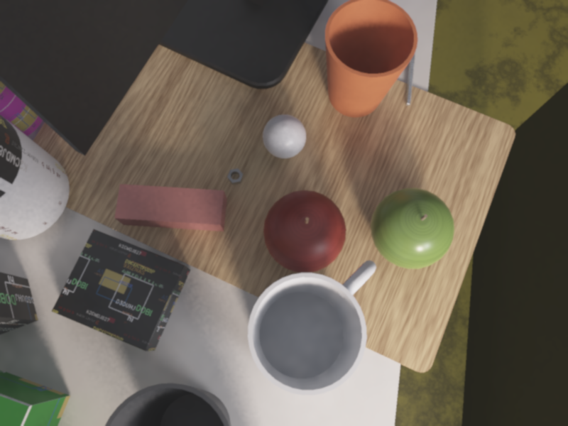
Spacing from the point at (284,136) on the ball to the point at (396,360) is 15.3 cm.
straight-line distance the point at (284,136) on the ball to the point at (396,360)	15.3 cm
